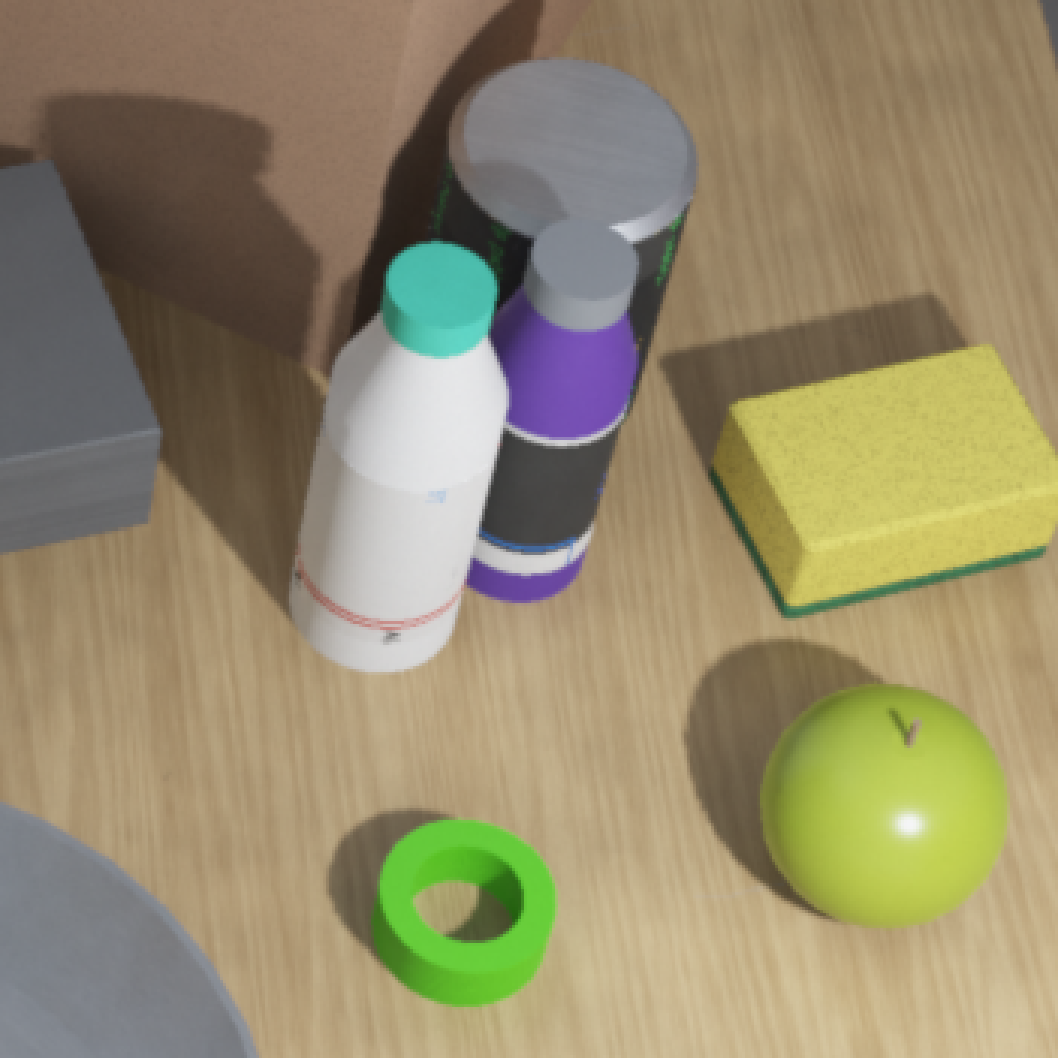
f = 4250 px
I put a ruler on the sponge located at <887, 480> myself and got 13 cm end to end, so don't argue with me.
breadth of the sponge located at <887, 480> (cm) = 8.9
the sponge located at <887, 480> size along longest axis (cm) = 13
